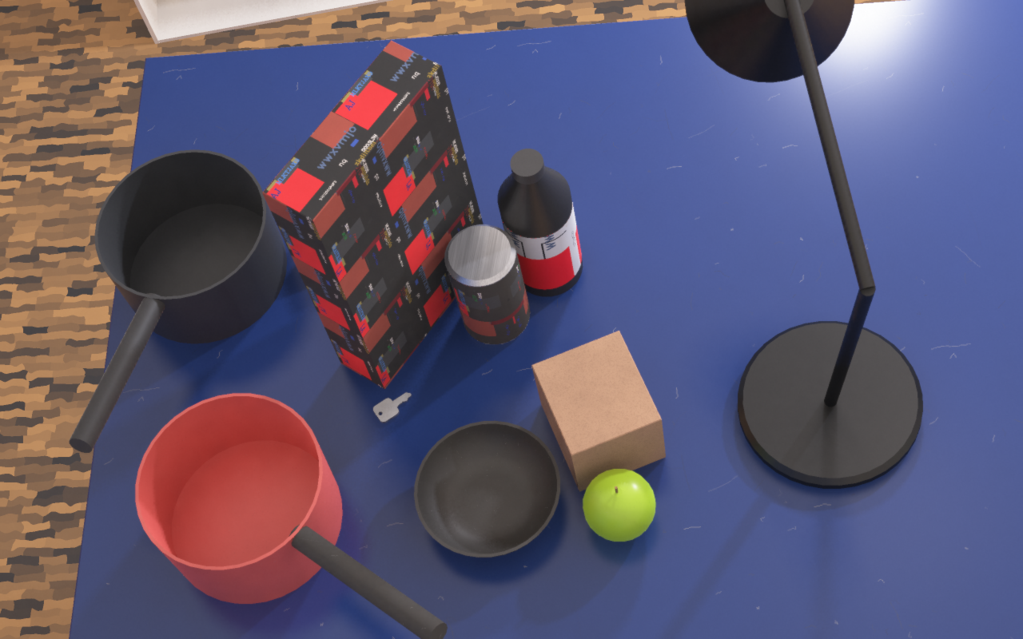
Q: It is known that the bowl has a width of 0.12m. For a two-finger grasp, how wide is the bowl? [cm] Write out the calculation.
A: Real size = 12.0 cm (as stated)
No estimate is needed, so the answer is 12.0 cm.
